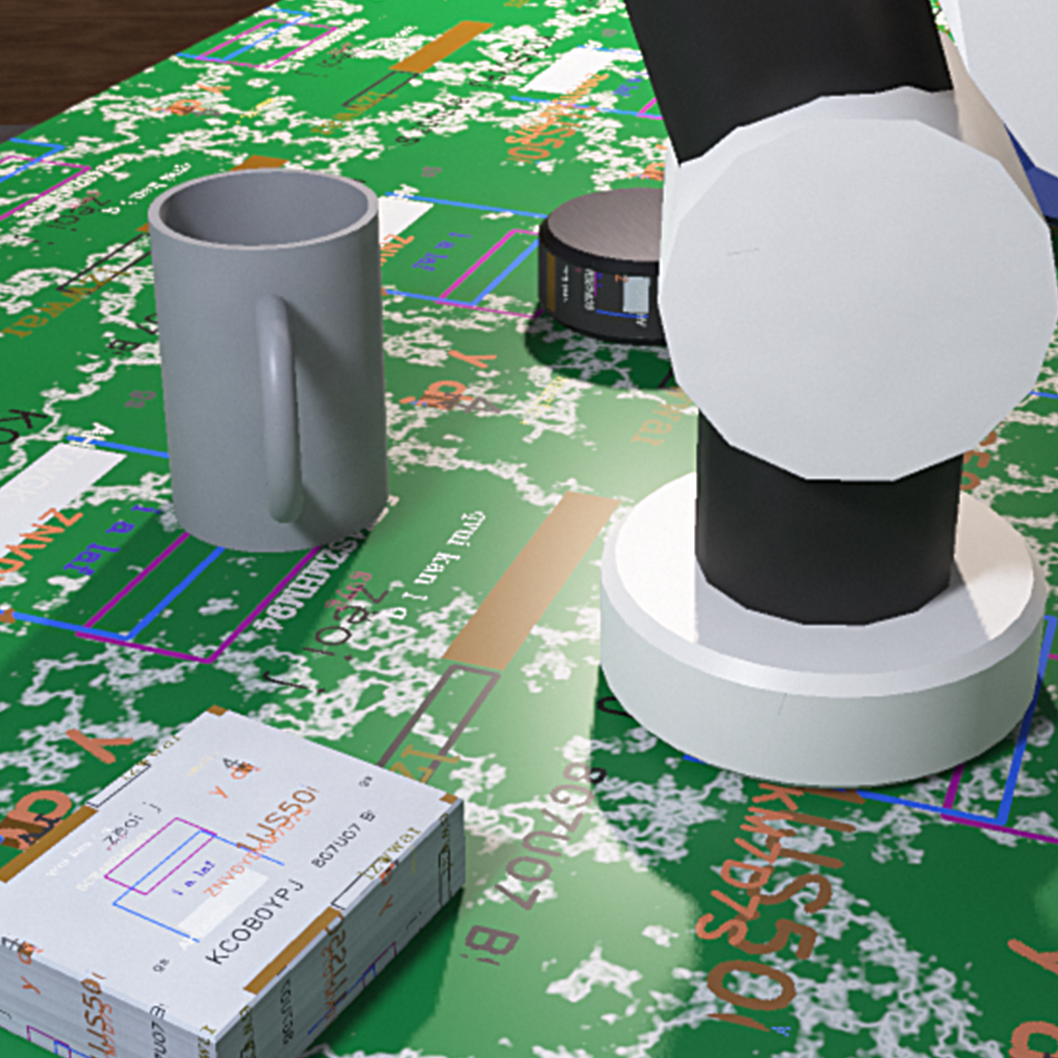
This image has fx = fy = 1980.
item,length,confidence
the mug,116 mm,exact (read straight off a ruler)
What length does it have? 116 mm
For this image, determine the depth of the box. 410 mm
